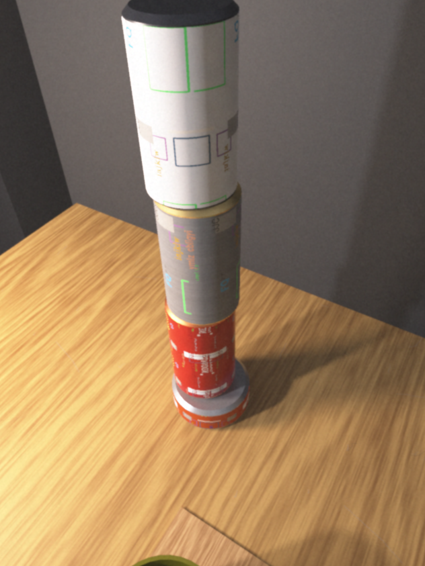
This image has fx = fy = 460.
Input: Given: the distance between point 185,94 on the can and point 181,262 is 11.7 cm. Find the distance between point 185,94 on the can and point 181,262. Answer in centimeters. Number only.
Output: 11.7
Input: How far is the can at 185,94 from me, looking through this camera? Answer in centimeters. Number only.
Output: 22.4
